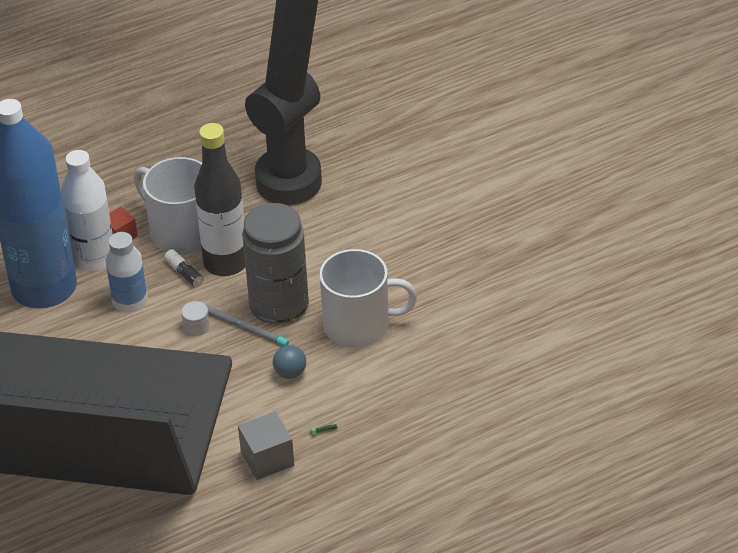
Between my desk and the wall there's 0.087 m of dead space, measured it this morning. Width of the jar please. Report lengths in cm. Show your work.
Distance ≈ 268.0 cm
Edges: (245, 266), (306, 260)
Apparent span = √((306 - 245)² + (266 - 260)²) = 61 px
Focal length ≈ 2120 px
True span = distance · apparent span / focal length = 268.0 · 61 / 2120 = 7.7 cm
